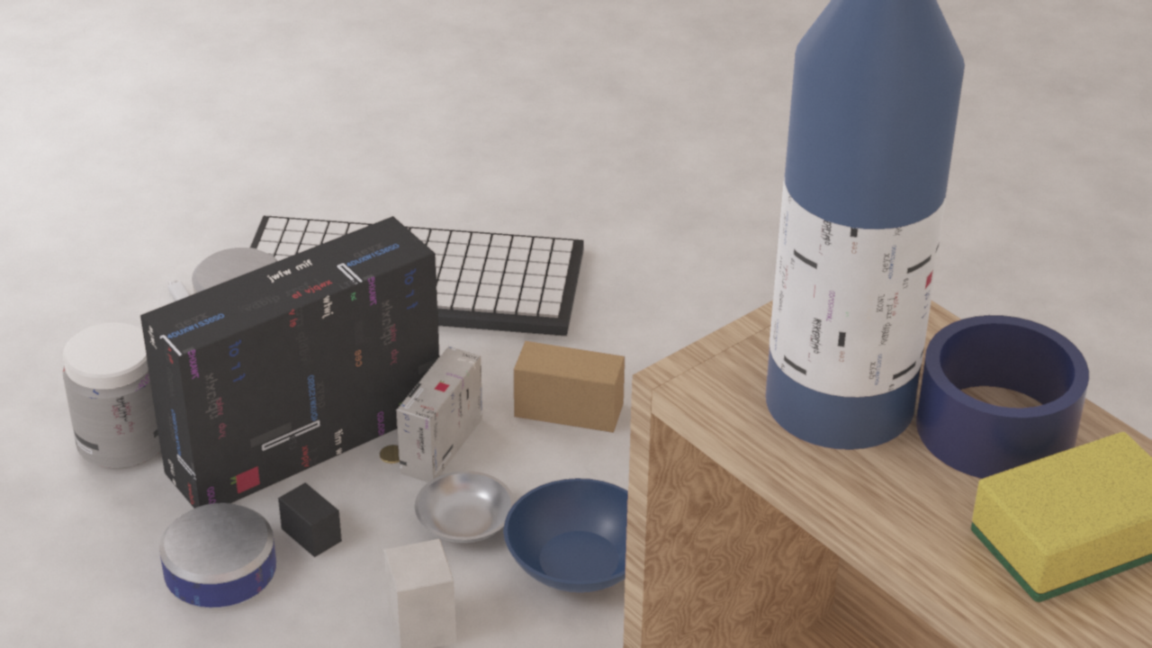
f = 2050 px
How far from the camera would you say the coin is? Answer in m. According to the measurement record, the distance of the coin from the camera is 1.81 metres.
1.81 metres
